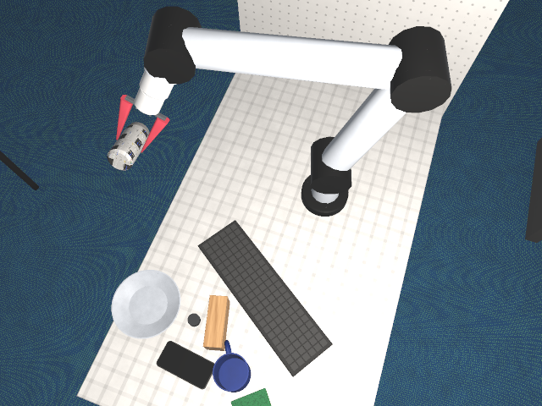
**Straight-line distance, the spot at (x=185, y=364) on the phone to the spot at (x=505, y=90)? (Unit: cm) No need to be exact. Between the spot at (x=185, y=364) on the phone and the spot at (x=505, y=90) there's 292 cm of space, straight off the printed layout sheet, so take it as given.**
It's 292 cm.

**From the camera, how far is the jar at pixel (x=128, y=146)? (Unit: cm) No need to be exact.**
143 cm from the camera.

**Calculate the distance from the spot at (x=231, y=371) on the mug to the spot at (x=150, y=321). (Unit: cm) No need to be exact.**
It comes to 34 cm.

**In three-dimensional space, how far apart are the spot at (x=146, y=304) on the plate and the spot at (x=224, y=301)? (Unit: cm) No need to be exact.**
Straight line: 31 cm.

